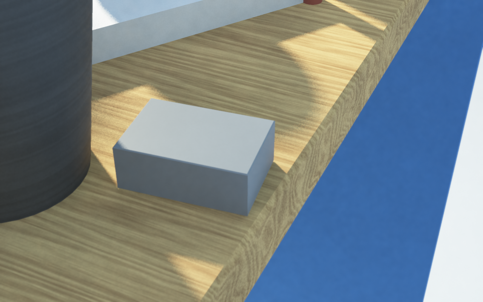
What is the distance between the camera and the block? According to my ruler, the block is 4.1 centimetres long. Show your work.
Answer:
Physical size = 4.1 cm, as given
Edge pixels: (120, 137), (268, 170)
Size in pixels = sqrt((268 - 120)^2 + (170 - 137)^2) = 152 px
Focal length: about 710 px
Depth = focal length * physical size / size in pixels = 710 * 4.1 / 152 = 19.2 cm
